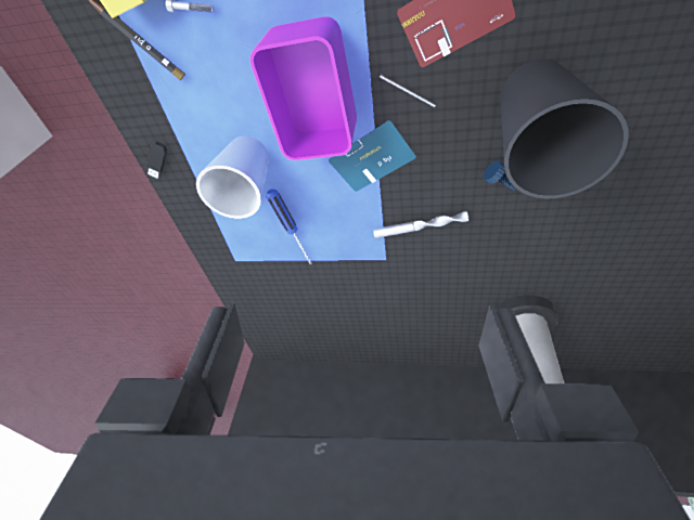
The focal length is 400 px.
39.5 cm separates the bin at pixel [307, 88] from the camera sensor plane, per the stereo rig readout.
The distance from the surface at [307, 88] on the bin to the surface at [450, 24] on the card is 14.3 cm.
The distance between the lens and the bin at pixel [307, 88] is 39.5 cm.
